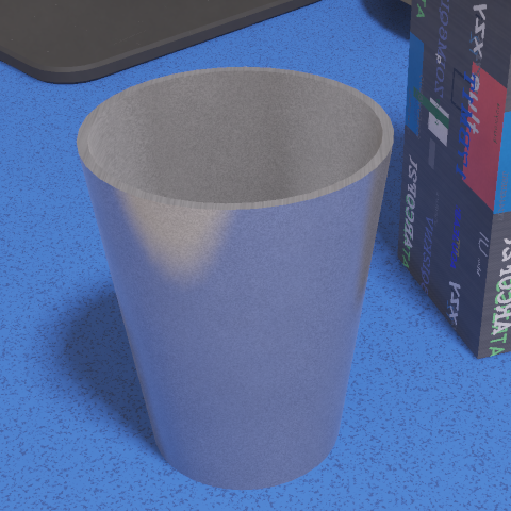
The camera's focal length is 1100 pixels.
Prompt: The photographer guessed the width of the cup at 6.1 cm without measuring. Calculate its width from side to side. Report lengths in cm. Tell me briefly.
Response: 7.4 cm wide.

